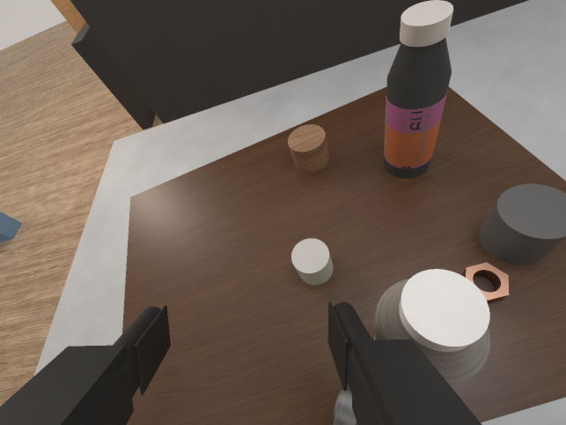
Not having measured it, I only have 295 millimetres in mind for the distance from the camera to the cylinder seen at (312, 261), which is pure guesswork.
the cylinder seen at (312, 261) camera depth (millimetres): 238
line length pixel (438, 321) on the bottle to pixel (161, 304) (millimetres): 260
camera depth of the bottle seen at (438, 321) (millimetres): 111
